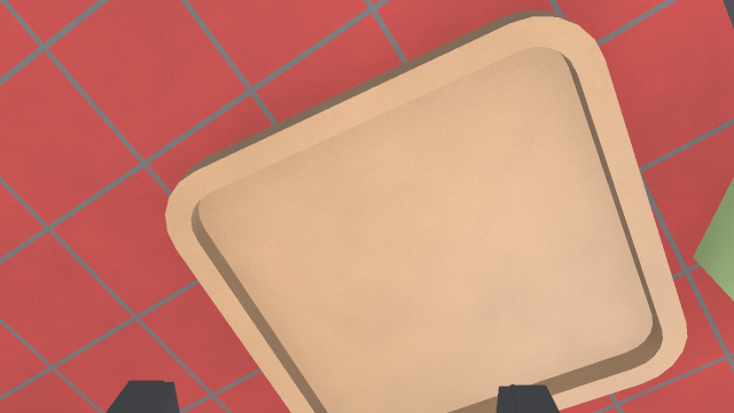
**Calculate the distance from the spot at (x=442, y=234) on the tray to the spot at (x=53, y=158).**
about 114 mm

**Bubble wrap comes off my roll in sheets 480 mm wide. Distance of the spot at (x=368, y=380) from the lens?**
about 199 mm

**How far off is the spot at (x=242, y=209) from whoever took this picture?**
about 172 mm

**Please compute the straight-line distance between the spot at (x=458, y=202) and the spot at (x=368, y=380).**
about 71 mm

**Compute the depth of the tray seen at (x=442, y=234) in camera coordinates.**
about 174 mm

